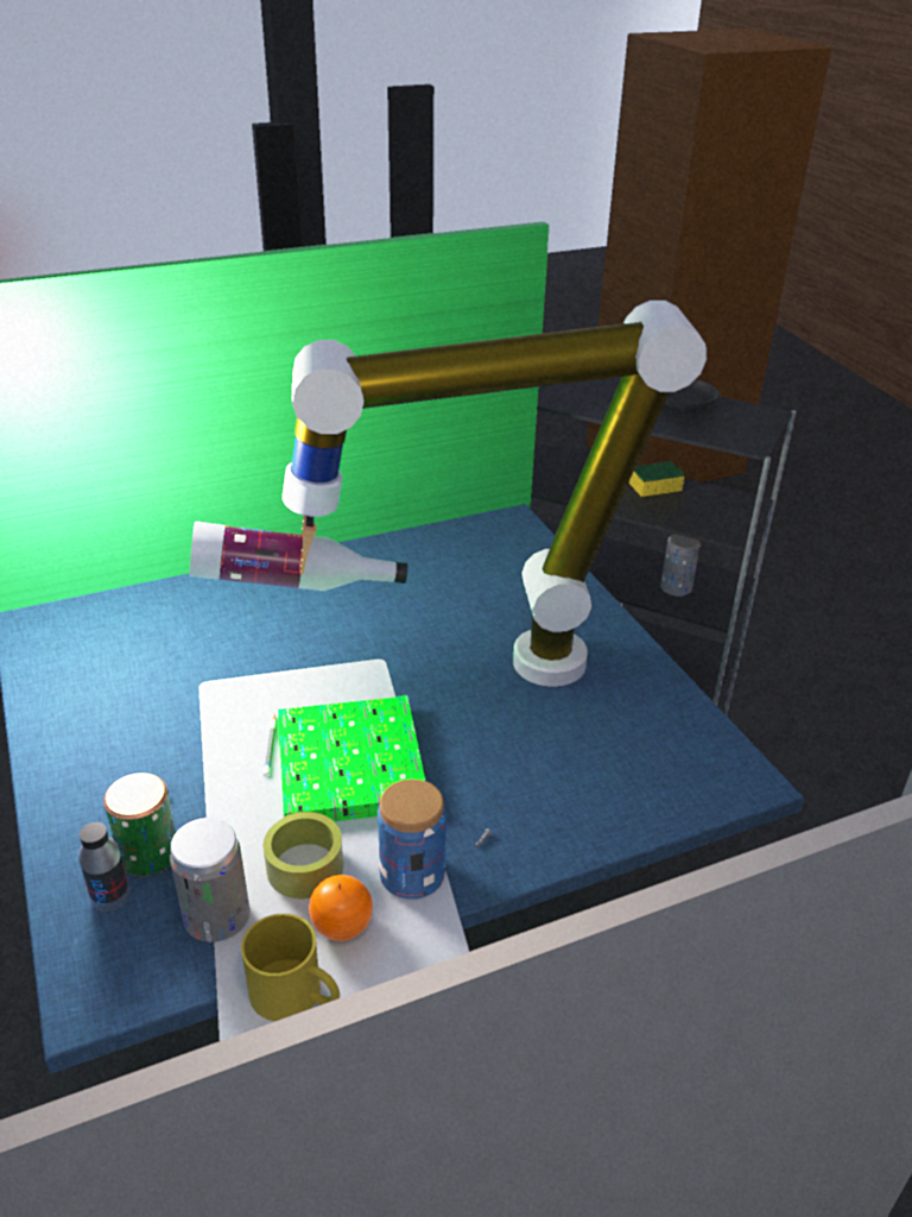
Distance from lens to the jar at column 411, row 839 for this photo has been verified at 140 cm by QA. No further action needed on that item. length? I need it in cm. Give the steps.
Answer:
Distance = 140.0 cm (from the question)
Edge pixels: (412, 780), (412, 899)
Size in pixels = 899 - 780 = 119 px
Focal length ≈ 1040 px
Physical size = distance * size in pixels / focal length = 140.0 * 119 / 1040 = 16.0 cm
